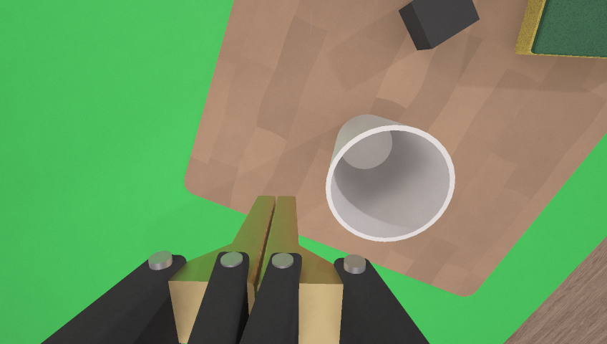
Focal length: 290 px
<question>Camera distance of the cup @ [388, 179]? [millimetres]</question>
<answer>250</answer>
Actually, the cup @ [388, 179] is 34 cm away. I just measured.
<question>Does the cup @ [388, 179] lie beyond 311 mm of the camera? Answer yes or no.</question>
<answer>Yes.</answer>
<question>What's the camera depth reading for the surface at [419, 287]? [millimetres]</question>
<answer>452</answer>
